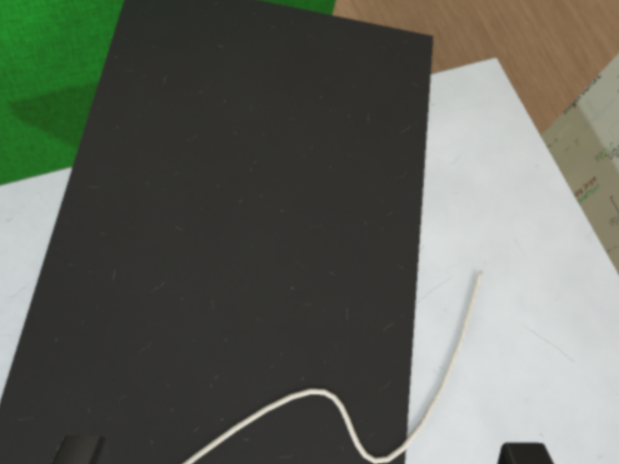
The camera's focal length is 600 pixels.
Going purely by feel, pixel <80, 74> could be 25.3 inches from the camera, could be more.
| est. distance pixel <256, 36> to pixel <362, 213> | 6.7 inches |
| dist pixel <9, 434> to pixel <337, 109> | 12.6 inches |
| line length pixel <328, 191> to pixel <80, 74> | 18.2 inches |
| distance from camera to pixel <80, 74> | 29.8 inches |
